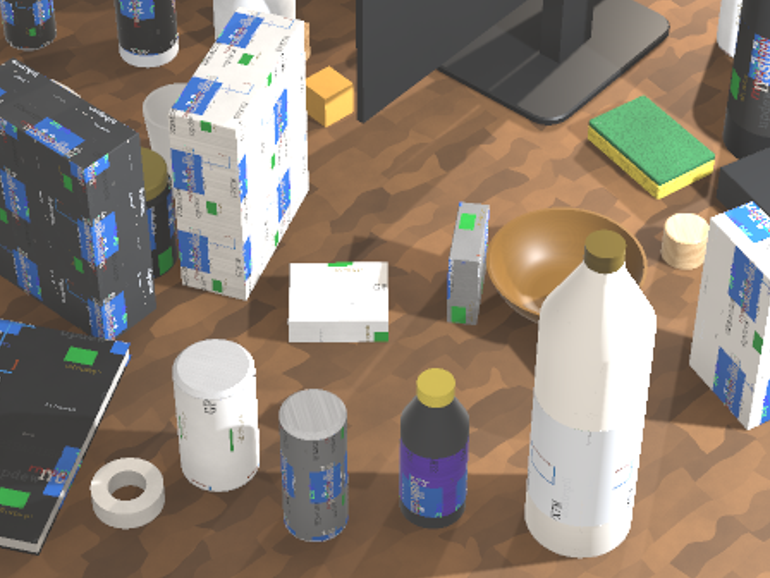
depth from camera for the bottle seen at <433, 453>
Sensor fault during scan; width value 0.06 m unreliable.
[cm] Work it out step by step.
Real size ≈ 5.3 cm
Opposite edges: (402, 447), (469, 449)
Size in the image = sqrt((469 - 402)^2 + (449 - 447)^2) = 67 px
Focal length ≈ 2150 px
Distance = focal length * real size / size in the image = 2150 * 5.3 / 67 = 170.1 cm
